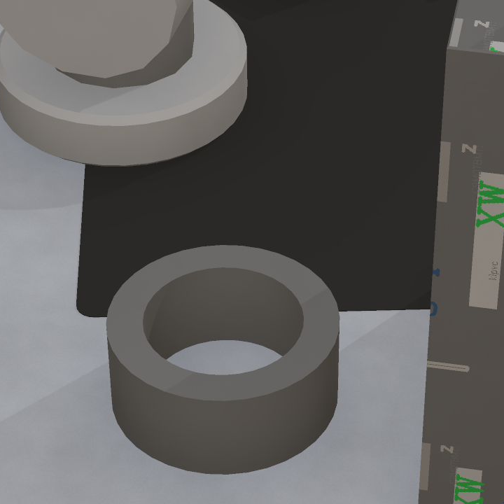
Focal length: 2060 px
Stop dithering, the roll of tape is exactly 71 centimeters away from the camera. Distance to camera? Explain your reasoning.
Distance from the camera = 71.0 cm (from the question)
Answer: 71.0 cm
